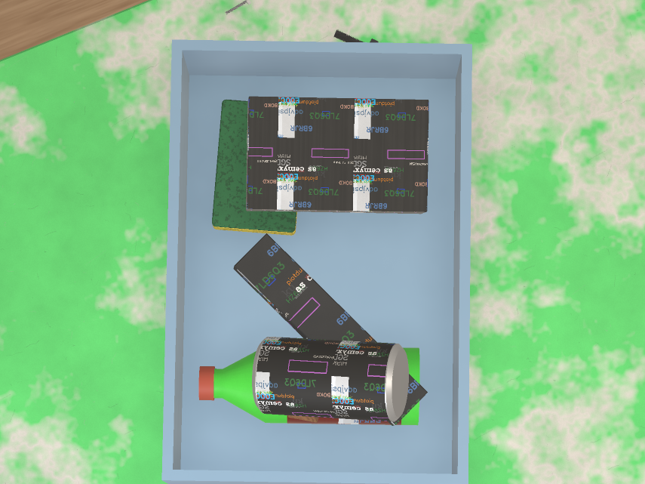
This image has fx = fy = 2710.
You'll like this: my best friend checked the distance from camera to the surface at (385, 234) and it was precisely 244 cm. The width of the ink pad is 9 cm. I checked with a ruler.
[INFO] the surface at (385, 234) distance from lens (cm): 244
